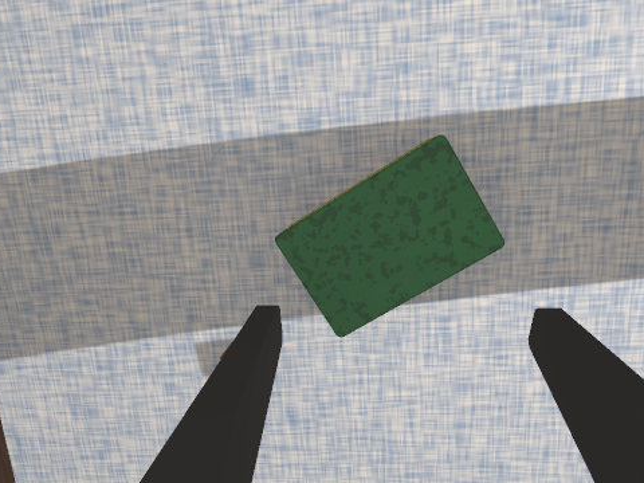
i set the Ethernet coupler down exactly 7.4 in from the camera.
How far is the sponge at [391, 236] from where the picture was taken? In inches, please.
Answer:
7.1 in
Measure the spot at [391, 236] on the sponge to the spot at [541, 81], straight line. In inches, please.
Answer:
4.3 in
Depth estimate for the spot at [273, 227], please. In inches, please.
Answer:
8.7 in
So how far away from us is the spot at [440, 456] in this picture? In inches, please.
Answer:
9.3 in
